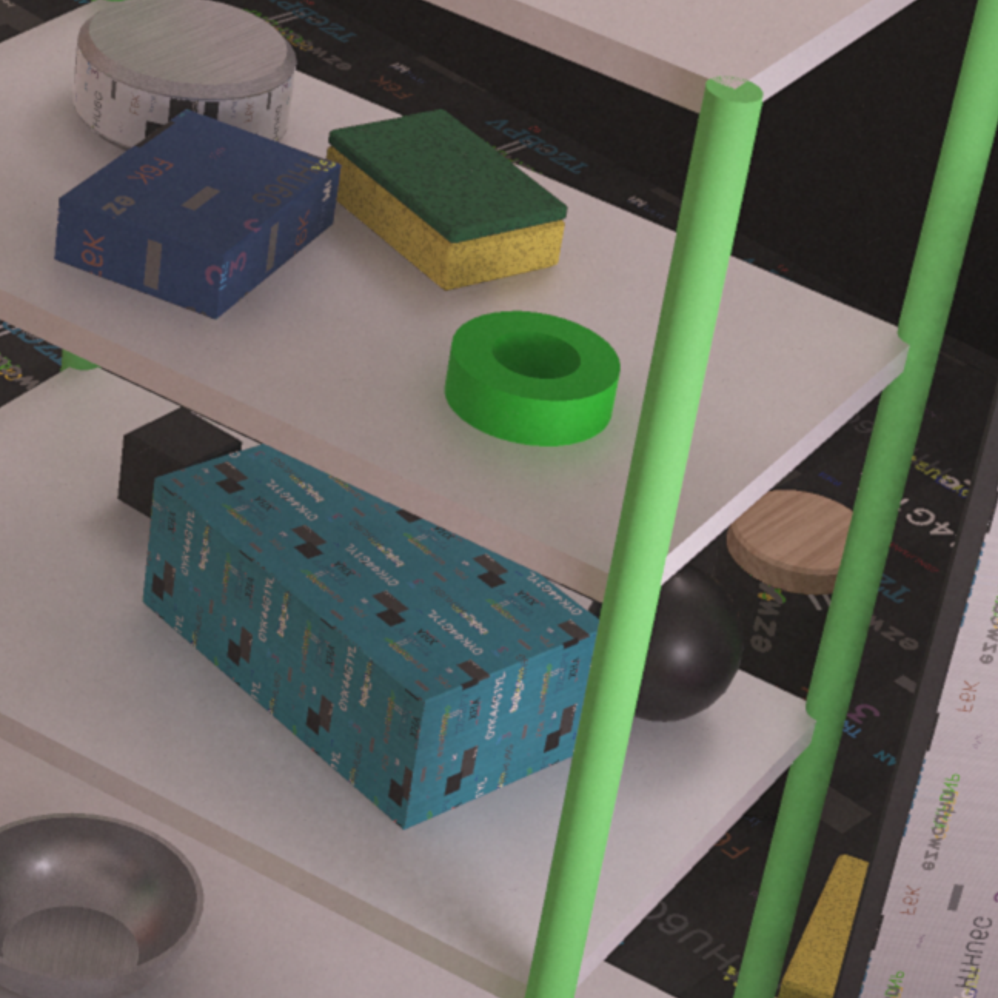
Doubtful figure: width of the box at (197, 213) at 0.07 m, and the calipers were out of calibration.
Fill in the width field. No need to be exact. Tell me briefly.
The box at (197, 213) has a width of 0.08 m.
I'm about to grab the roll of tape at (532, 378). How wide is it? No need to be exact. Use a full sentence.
Width-wise, the roll of tape at (532, 378) comes in at 0.06 m.
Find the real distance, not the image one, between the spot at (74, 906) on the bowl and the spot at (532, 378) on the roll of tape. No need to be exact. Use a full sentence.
The direct distance between the spot at (74, 906) on the bowl and the spot at (532, 378) on the roll of tape works out to 0.43 m.
